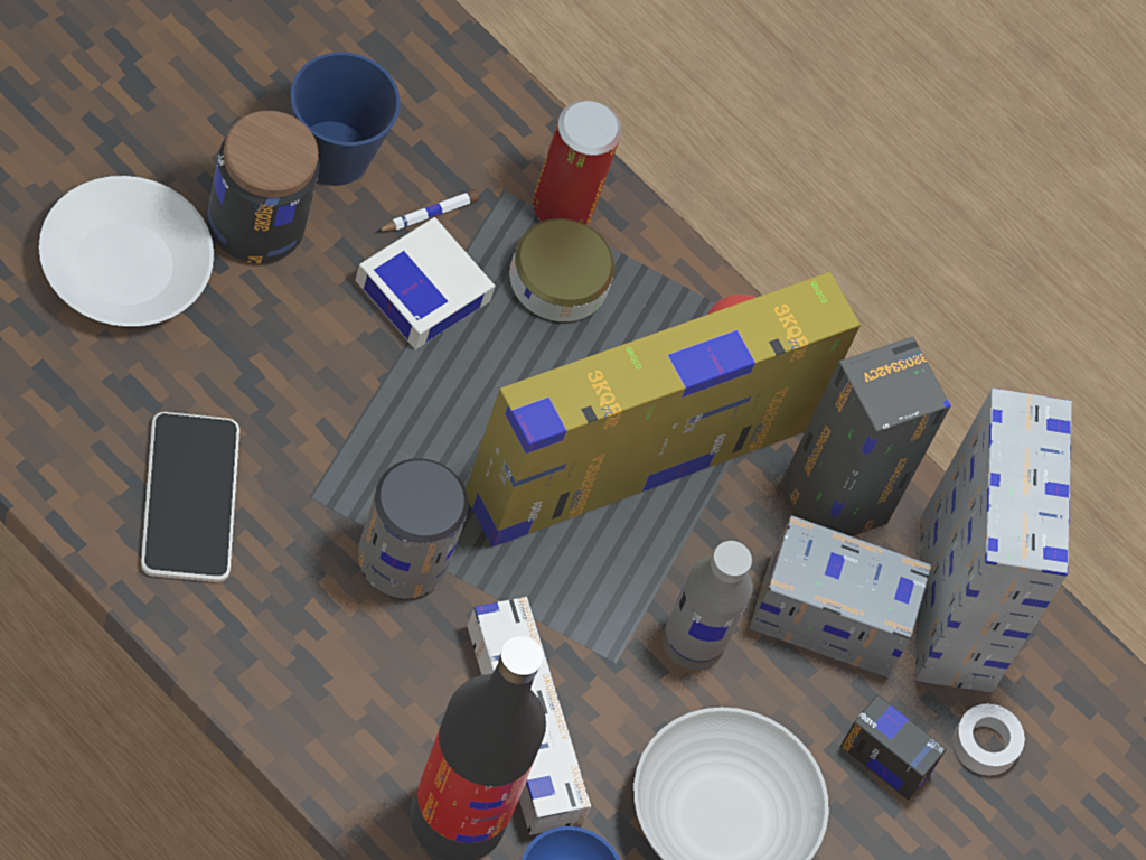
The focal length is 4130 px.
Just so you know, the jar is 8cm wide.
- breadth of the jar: 8cm.
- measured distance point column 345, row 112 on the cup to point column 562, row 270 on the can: 24cm.
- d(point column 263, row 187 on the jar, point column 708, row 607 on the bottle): 50cm.
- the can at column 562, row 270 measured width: 8cm.
